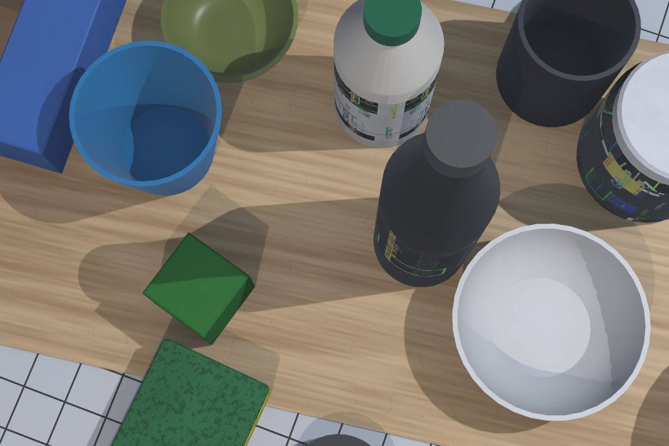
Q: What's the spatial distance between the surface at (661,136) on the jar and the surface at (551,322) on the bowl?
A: 13.8 centimetres
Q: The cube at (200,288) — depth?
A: 61.9 centimetres
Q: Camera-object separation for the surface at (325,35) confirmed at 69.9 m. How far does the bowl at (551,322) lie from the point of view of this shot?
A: 65.4 centimetres
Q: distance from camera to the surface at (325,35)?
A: I think there's been a mix-up: it looks like 69.9 centimetres, not 69.9 m.
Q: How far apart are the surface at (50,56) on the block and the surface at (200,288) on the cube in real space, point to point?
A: 17.2 centimetres
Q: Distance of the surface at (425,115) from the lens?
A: 66.6 centimetres
